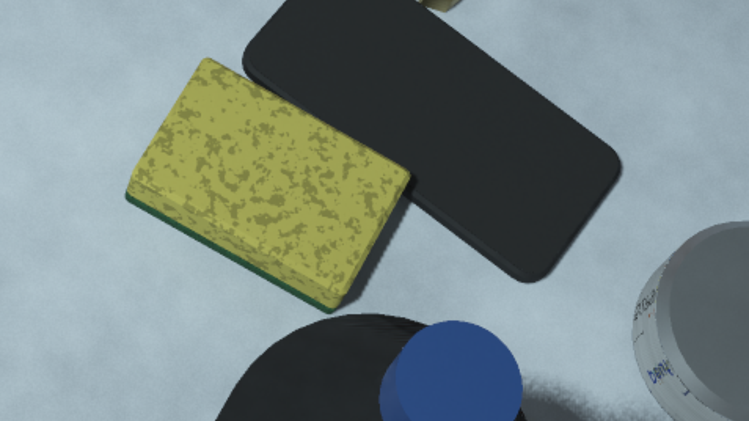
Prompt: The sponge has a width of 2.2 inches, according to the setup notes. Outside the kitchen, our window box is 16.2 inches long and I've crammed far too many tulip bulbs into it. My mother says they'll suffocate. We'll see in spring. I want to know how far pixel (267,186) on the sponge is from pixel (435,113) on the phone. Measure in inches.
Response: 3 inches

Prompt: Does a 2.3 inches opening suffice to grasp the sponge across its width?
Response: yes

